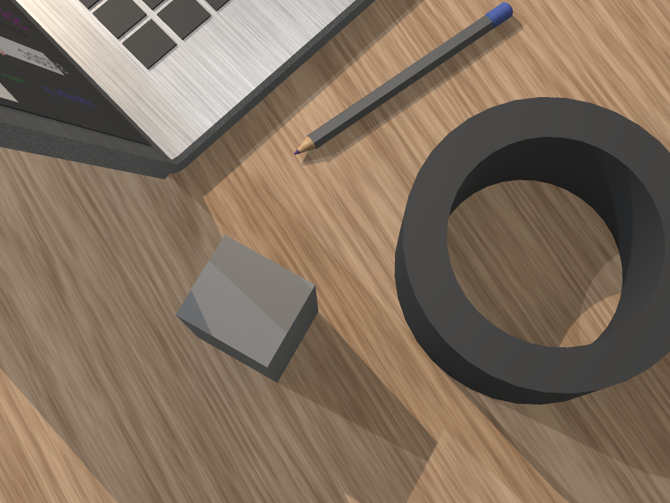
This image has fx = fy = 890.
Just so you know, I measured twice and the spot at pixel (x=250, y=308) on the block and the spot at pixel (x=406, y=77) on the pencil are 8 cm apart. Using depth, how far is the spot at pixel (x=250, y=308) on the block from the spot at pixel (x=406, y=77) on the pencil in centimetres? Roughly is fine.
8 cm.
